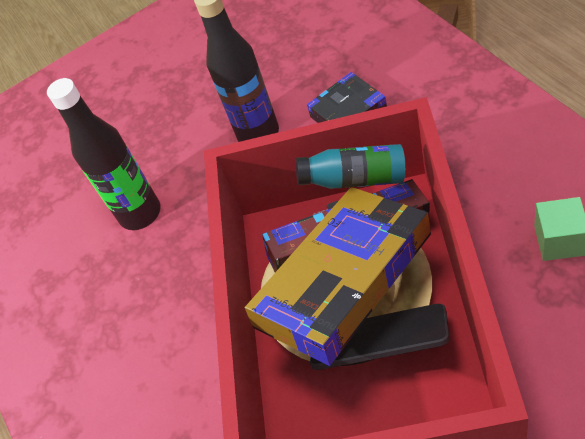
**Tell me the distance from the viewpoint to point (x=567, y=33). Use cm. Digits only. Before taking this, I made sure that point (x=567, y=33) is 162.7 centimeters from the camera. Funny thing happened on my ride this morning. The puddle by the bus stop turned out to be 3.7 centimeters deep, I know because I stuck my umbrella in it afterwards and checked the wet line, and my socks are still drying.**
162.7

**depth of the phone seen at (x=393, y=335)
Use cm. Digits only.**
62.3

